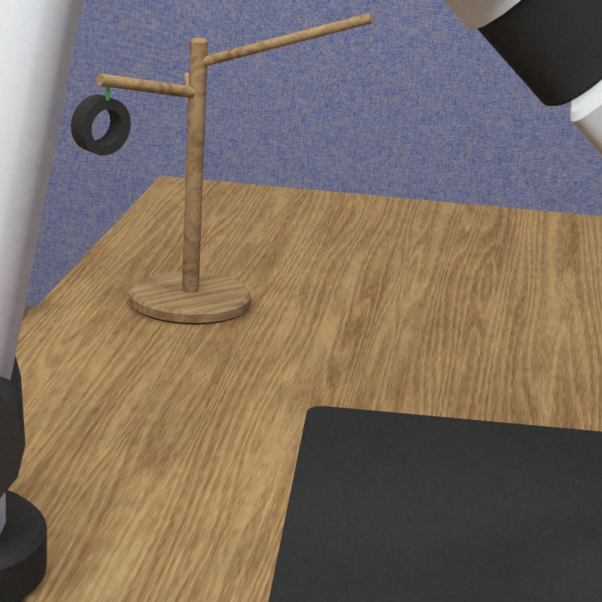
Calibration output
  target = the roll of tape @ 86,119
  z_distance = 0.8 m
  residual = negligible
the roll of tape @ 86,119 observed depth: 0.8 m
